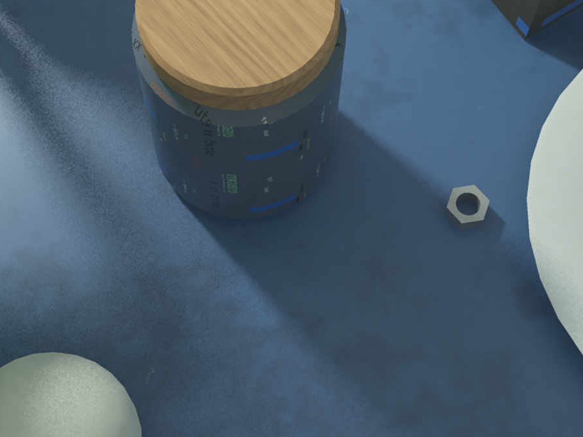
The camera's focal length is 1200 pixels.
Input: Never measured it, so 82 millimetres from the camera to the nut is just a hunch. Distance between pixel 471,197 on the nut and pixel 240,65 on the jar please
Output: About 148 millimetres.
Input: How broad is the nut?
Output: About 16 millimetres.
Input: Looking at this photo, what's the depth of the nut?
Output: About 511 millimetres.
